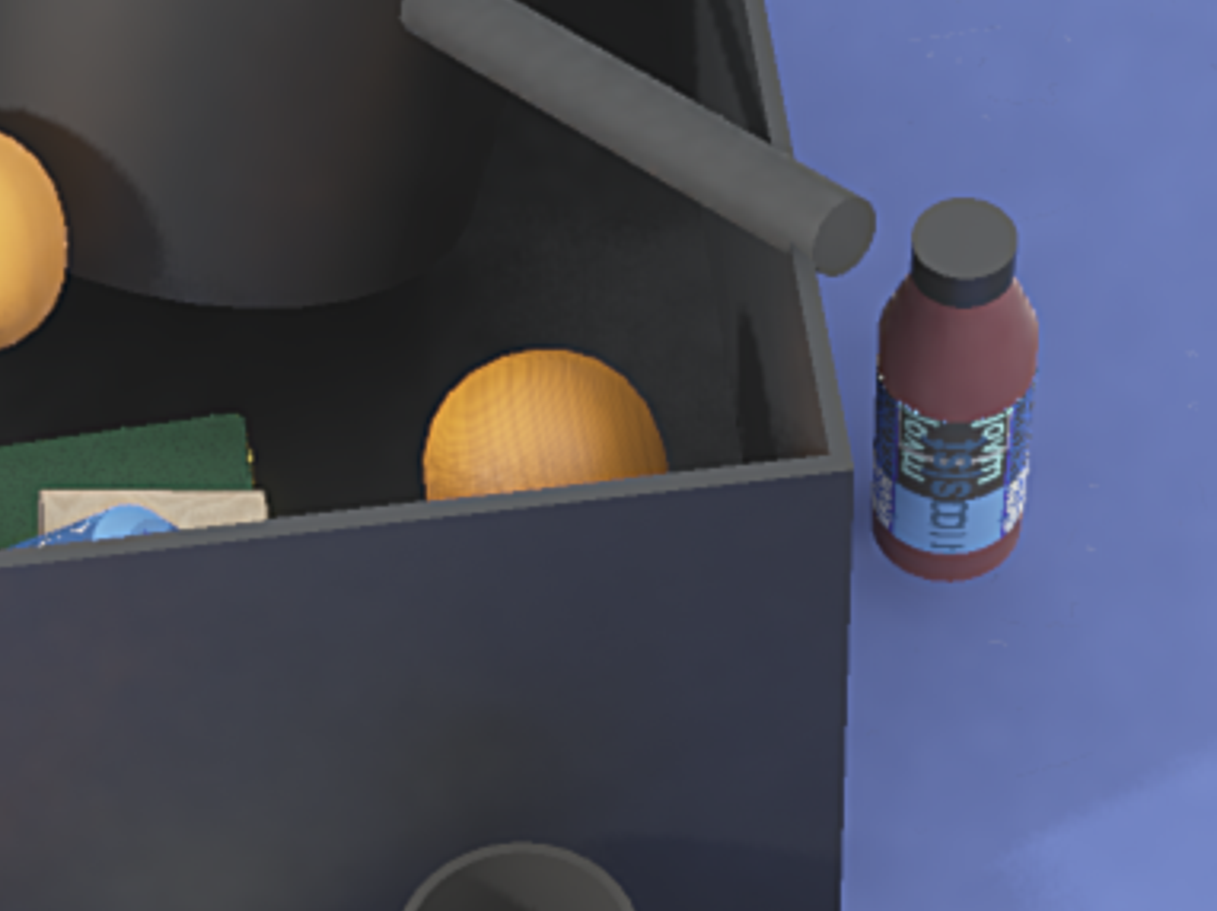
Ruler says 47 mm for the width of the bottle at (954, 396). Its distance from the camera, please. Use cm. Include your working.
Real span = 4.7 cm (as stated)
Opposite edges: (879, 386), (1035, 393)
Apparent span = √((1035 - 879)² + (393 - 386)²) = 156 px
Focal length ≈ 3670 px
Depth = focal length · real span / apparent span = 3670 · 4.7 / 156 = 110.6 cm
